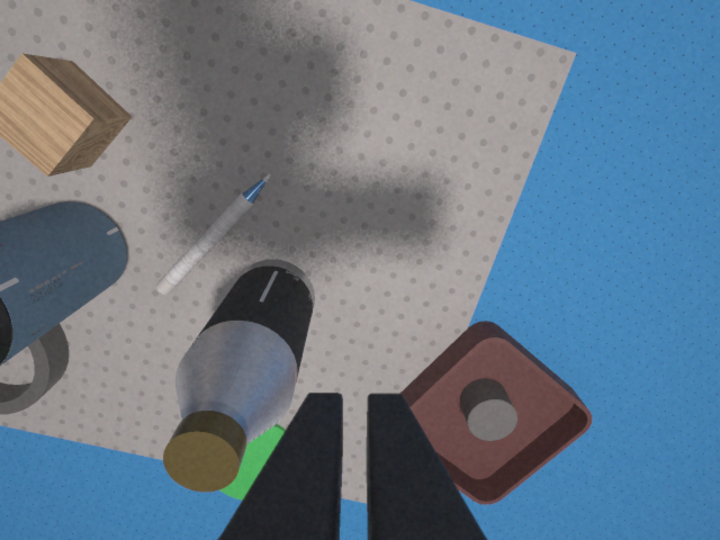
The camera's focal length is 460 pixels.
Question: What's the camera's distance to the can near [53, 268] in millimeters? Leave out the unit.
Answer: 247

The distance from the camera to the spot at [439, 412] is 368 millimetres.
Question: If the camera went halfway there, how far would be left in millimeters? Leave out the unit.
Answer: 184

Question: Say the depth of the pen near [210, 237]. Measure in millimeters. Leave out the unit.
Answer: 311

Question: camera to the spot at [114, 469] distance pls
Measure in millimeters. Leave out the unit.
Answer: 392

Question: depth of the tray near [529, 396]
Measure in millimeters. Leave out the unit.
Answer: 363

